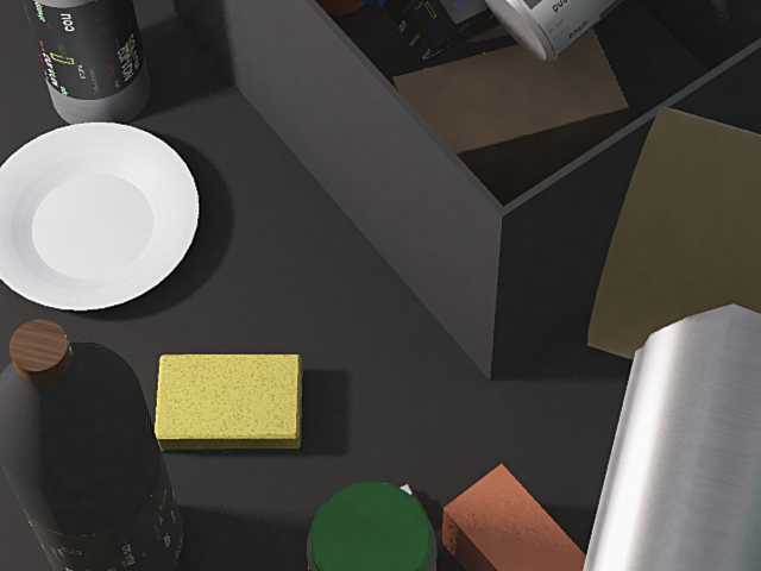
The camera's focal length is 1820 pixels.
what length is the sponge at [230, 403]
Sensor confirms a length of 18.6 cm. I'll go with the given 18.6 cm.
